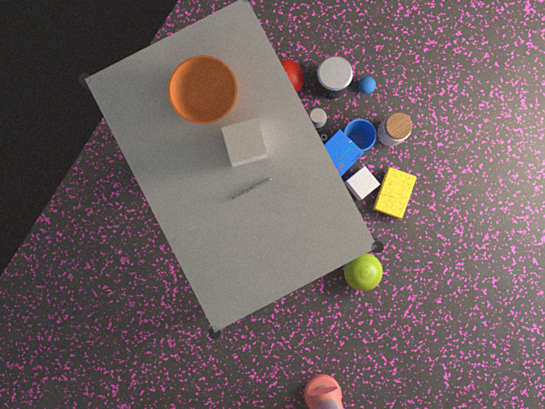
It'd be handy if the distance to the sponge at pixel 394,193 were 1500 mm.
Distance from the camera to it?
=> Maybe 1647 mm.
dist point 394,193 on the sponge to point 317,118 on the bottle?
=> The distance is about 238 mm.
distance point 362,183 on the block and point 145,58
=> Just about 681 mm.
